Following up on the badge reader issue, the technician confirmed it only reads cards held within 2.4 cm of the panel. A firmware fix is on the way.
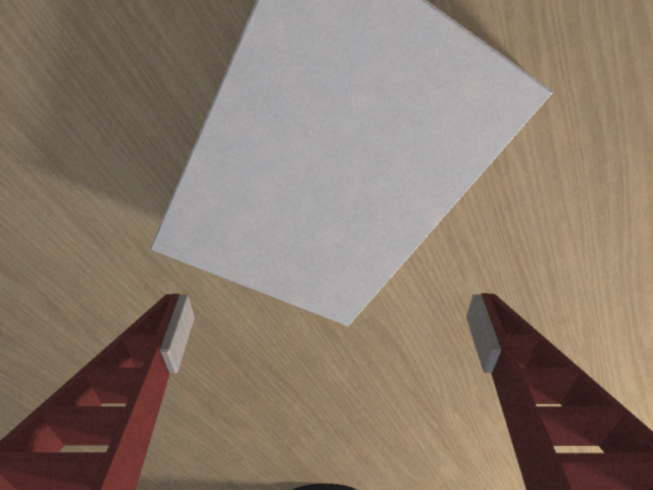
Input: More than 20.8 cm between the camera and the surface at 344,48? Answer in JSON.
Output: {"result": false}
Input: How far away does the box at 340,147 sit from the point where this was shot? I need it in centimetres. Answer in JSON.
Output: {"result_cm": 17.8}
